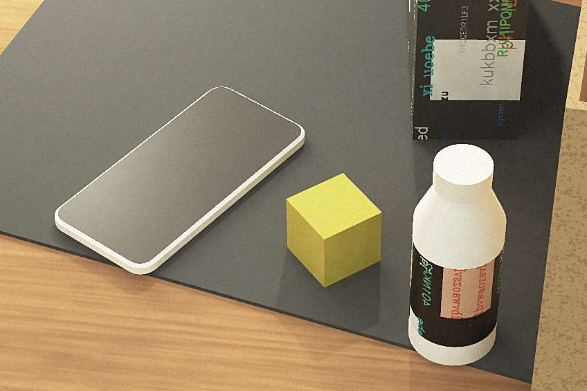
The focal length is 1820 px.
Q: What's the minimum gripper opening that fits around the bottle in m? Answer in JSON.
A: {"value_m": 0.047}
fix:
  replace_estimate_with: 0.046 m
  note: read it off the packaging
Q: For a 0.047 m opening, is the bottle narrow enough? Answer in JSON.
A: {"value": true}
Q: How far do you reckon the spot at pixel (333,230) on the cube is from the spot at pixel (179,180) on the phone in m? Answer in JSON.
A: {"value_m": 0.116}
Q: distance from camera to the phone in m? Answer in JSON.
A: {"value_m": 1.04}
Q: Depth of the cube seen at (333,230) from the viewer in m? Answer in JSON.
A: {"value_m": 0.975}
